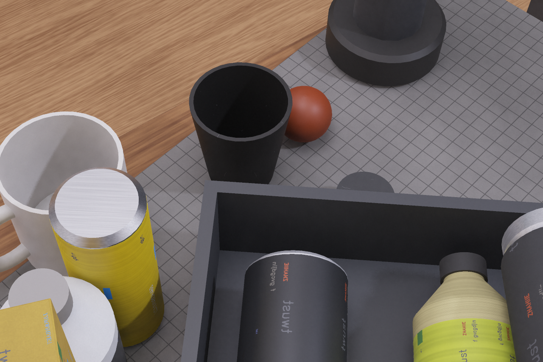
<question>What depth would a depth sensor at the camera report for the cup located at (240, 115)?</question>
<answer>633 mm.</answer>
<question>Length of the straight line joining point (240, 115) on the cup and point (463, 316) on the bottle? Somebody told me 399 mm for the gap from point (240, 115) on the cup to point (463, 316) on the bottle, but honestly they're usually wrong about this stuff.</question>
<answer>227 mm.</answer>
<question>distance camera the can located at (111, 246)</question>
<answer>455 mm.</answer>
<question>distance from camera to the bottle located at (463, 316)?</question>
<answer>504 mm.</answer>
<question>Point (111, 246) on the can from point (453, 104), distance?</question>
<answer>341 mm.</answer>
